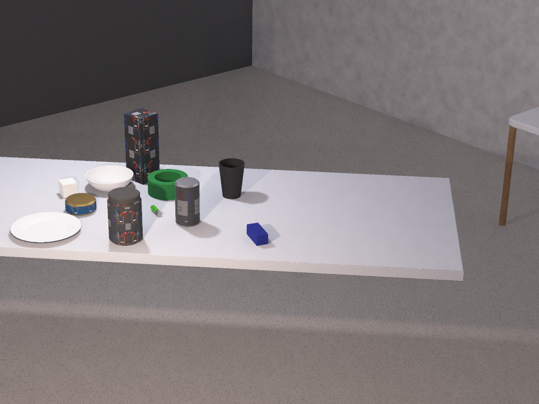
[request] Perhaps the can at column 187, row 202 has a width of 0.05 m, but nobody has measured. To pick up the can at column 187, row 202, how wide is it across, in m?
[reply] 0.06 meters
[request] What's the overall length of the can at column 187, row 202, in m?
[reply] 0.13 meters
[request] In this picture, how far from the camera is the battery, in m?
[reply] 3.04 meters
